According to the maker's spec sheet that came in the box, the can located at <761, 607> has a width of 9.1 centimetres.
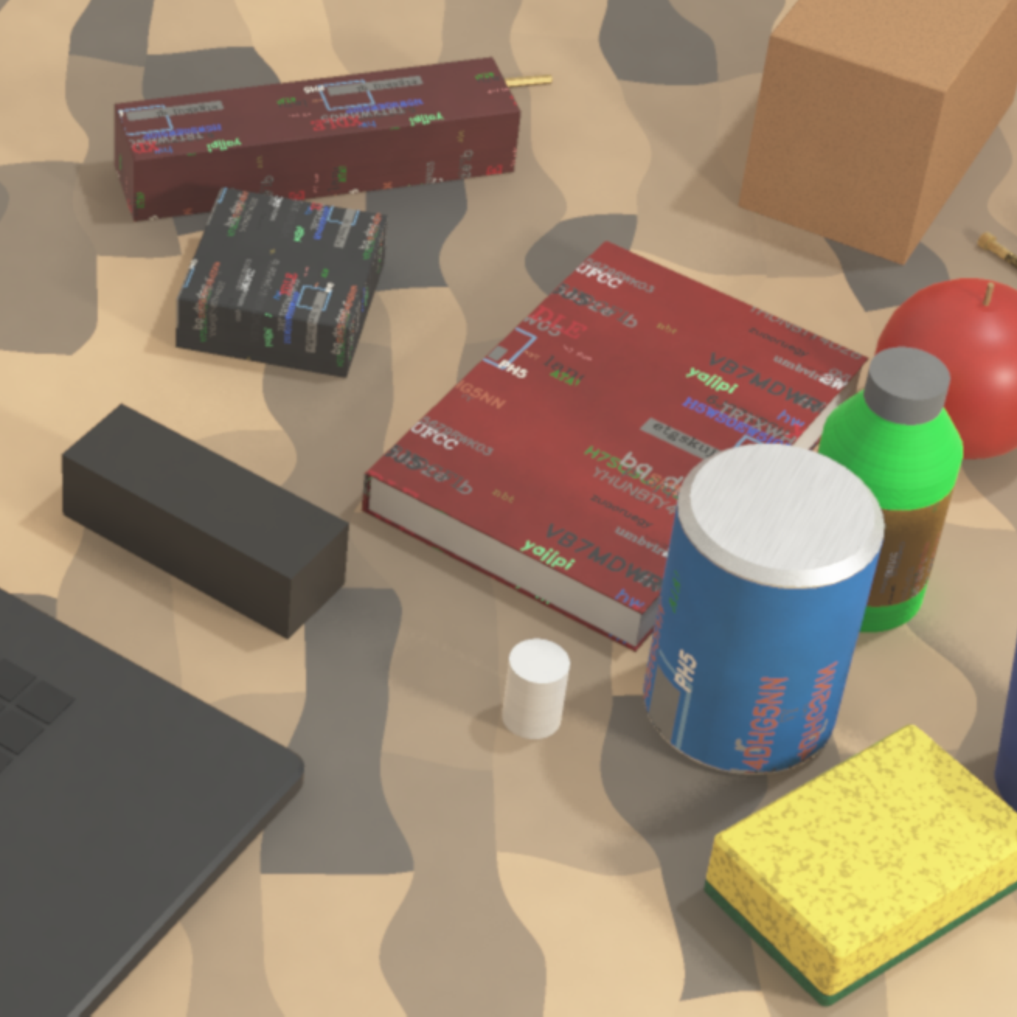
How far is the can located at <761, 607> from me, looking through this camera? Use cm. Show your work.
Actual size = 9.1 cm (as stated)
Opposite edges: (662, 584), (858, 633)
Size in pixels = sqrt((858 - 662)^2 + (633 - 584)^2) = 202 px
Focal length: about 2870 px
Distance from the camera = focal length * actual size / size in pixels = 2870 * 9.1 / 202 = 129.3 cm
